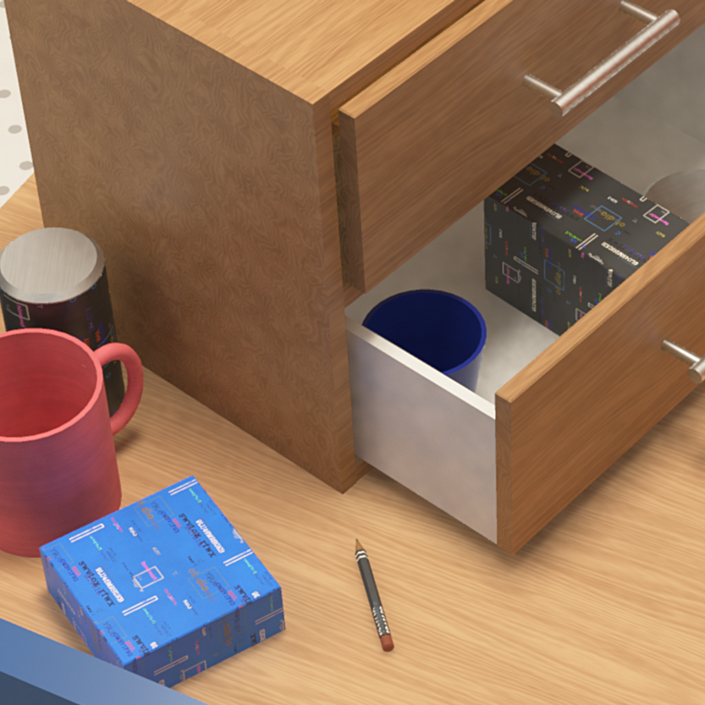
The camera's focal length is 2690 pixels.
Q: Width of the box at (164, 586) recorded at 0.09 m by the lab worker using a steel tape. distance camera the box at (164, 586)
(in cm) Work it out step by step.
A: Real size = 9.0 cm (given)
Endpoints: (77, 631), (248, 546)
Size in the image = √((248 - 77)² + (631 - 546)²) = 191 px
Distance = focal length × real size / size in the image = 2690 × 9.0 / 191 = 126.8 cm
